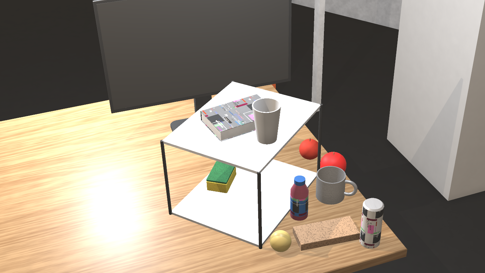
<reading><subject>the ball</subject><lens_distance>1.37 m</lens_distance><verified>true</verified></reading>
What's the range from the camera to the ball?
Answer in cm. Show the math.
Distance = 137.0 cm (your figure)
There's nothing to calculate: the depth is 137.0 cm.
